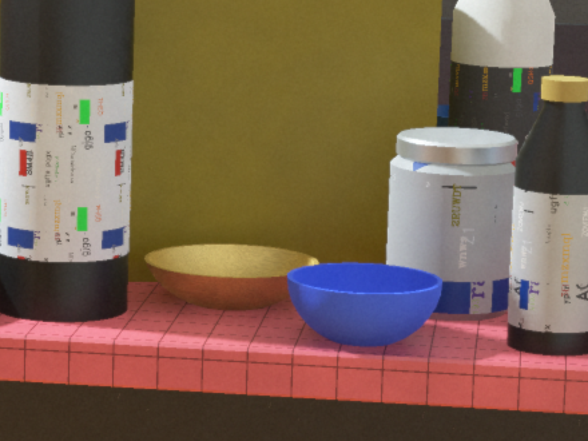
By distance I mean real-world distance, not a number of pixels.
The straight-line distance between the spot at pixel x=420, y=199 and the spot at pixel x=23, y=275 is 0.27 meters.
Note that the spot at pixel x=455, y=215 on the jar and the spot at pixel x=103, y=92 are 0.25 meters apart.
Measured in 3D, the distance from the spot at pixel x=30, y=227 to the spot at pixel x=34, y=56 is 0.11 meters.
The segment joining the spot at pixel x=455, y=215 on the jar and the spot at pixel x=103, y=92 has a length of 0.25 meters.
